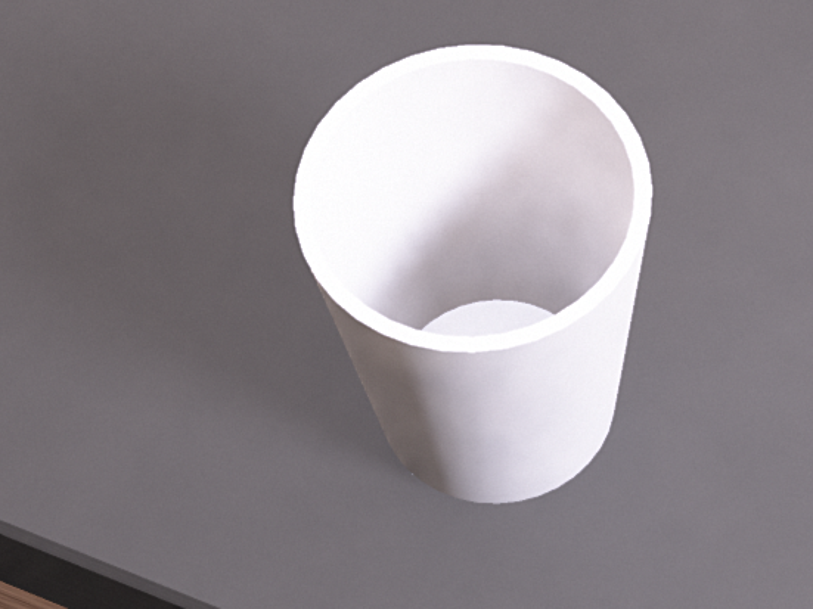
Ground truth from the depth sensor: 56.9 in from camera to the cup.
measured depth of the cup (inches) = 56.9
